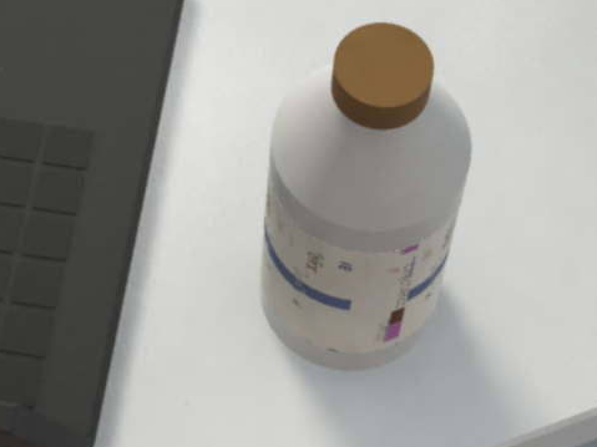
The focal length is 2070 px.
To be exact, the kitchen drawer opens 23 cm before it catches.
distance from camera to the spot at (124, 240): 73.6 cm
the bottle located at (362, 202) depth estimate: 63.4 cm
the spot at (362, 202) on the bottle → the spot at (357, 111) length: 3.4 cm
